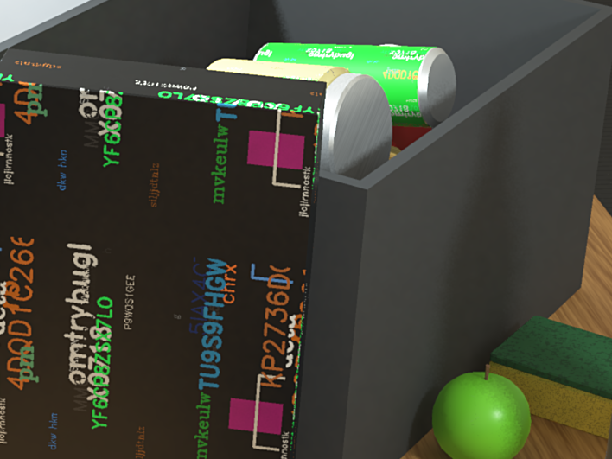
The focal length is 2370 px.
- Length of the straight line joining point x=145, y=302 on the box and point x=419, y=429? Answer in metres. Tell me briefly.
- Straight-line distance, point x=145, y=302 on the box to point x=419, y=429: 0.28 m.
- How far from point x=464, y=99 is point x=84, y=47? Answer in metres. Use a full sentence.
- Taking depth into account, point x=84, y=47 and point x=464, y=99 are 0.31 m apart.
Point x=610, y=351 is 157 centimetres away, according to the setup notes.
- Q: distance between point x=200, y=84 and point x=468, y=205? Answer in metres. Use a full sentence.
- A straight line from point x=200, y=84 to point x=468, y=205 would be 0.27 m long.
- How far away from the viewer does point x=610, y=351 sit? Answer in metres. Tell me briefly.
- Along the camera's viewing axis, point x=610, y=351 is 1.57 m out.
